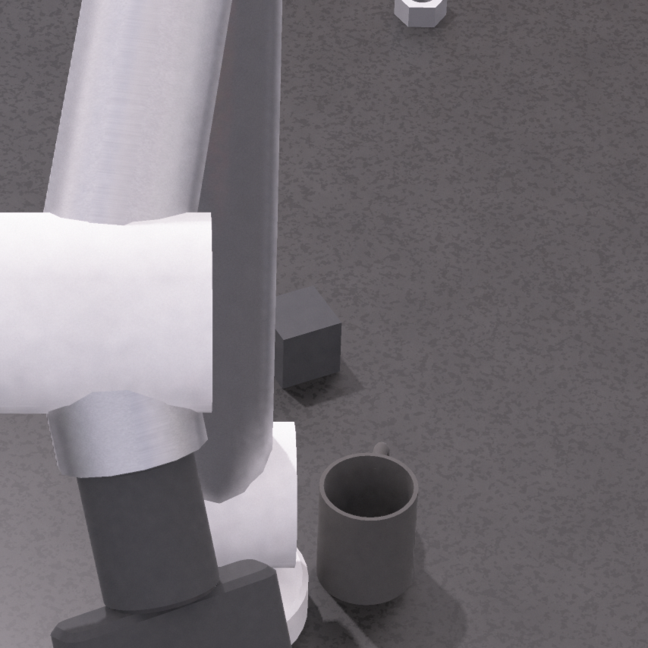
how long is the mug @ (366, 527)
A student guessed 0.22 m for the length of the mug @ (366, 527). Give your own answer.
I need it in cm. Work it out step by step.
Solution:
Depth ≈ 207.9 cm
Opposite edges: (364, 604), (369, 453)
Size in pixels = sqrt((369 - 364)^2 + (604 - 453)^2) = 151 px
Focal length ≈ 3090 px
Physical size = depth * size in pixels / focal length = 207.9 * 151 / 3090 = 10.2 cm
